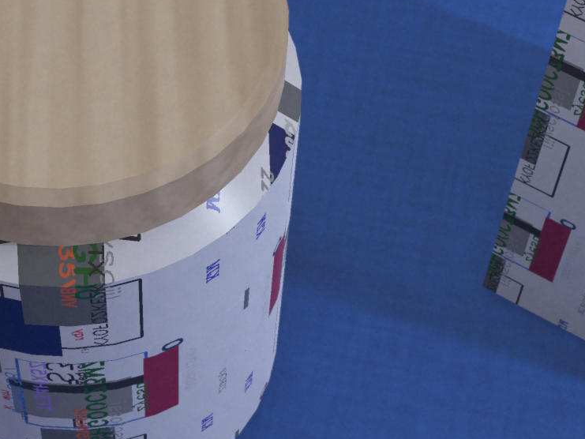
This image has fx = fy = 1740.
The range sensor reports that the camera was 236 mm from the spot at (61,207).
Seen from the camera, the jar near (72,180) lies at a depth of 236 mm.
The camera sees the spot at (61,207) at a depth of 236 mm.
